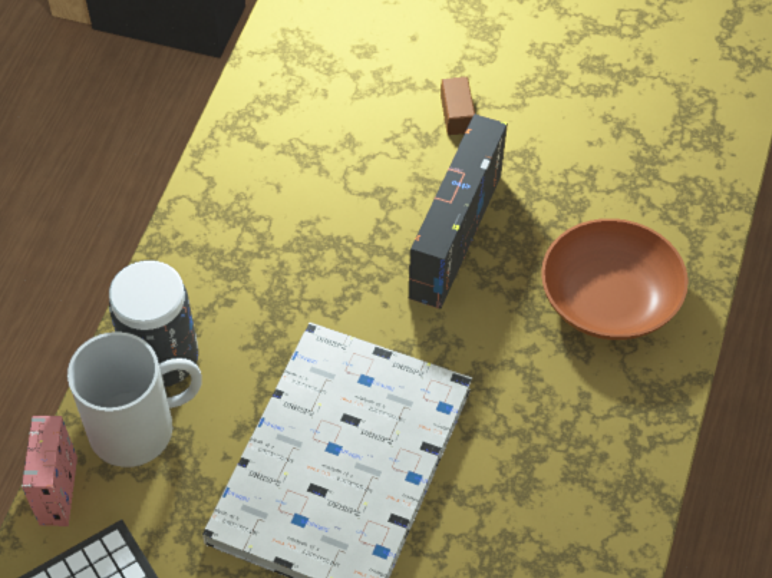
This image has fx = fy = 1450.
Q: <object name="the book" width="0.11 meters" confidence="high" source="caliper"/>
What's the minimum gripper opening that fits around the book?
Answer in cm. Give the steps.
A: Physical size ≈ 11.0 cm (your figure)
Answer: 11.0 cm
